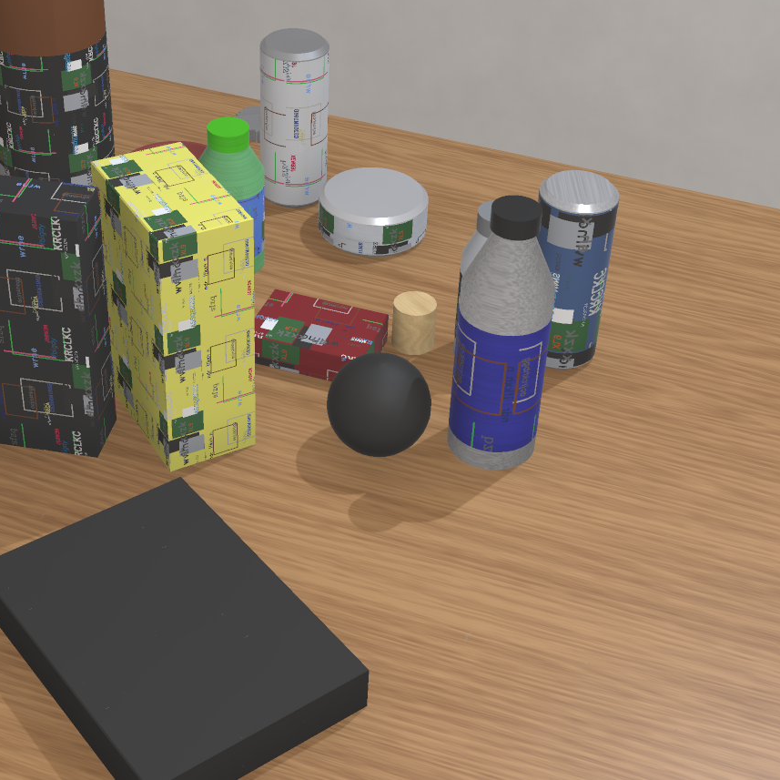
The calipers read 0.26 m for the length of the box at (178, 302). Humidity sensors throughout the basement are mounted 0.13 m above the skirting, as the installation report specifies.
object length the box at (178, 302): 0.26 m
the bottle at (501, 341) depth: 1.196 m
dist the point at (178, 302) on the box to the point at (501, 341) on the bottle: 0.253 m
